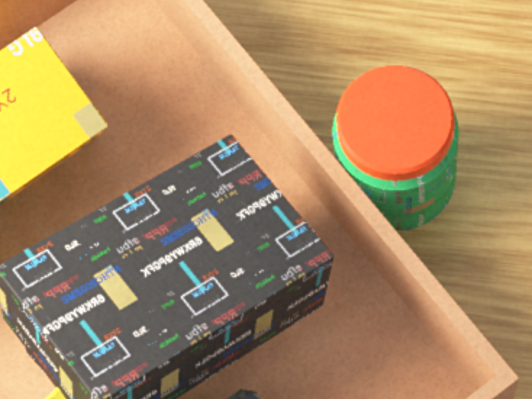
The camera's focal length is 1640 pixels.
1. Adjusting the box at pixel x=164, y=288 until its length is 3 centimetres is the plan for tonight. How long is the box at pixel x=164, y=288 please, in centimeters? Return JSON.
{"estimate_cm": 16.6}
